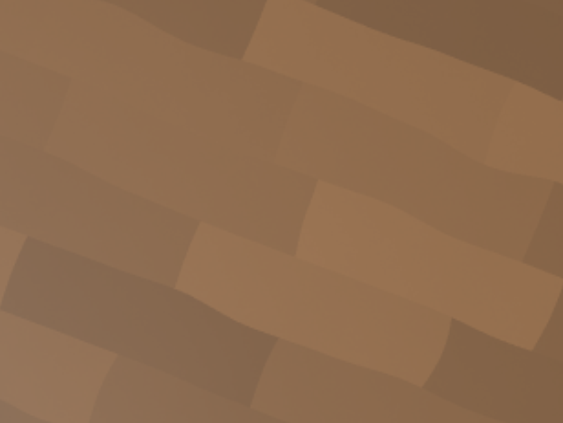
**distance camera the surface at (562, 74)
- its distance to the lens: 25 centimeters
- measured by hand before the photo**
Based on your figure, 25 centimeters.

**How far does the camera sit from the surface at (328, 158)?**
25 centimeters from the camera.

